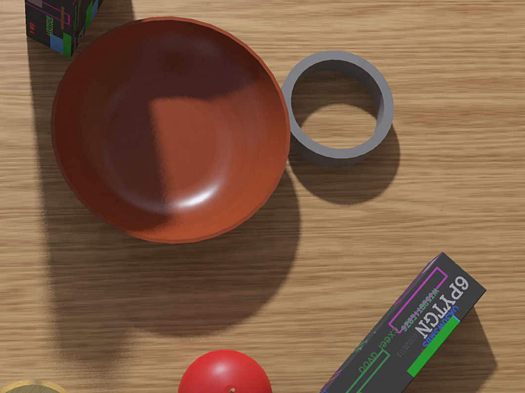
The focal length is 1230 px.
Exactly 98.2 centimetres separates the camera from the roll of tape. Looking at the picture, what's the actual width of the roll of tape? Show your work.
Distance = 98.2 cm (from the question)
Edge pixels: (289, 115), (393, 100)
Size in the image = sqrt((393 - 289)^2 + (115 - 100)^2) = 105 px
Actual size = distance * size in the image / focal length = 98.2 * 105 / 1230 = 8.4 cm
